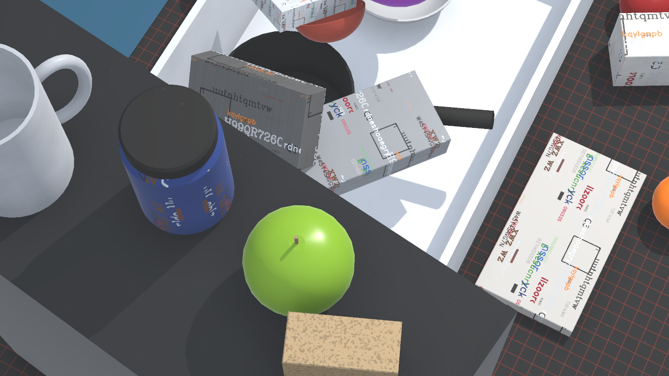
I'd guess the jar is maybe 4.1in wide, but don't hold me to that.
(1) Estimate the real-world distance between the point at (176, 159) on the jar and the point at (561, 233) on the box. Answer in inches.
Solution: 30
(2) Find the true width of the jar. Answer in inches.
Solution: 2.7
